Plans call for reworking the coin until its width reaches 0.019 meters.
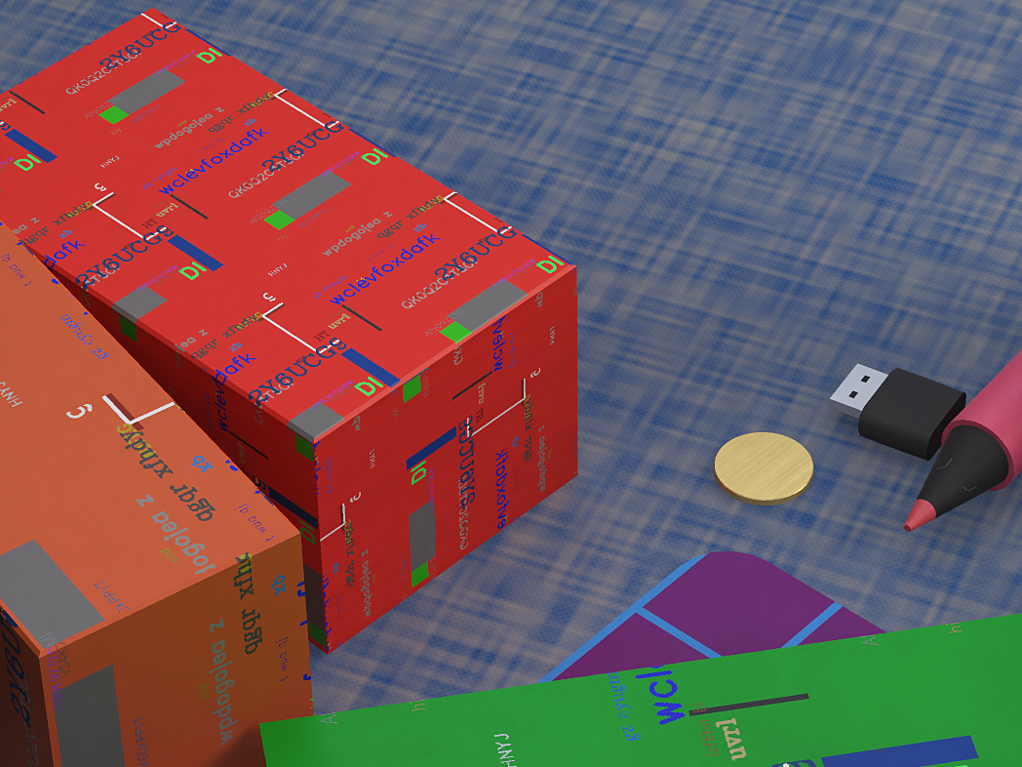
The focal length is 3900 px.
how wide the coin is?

0.022 meters.

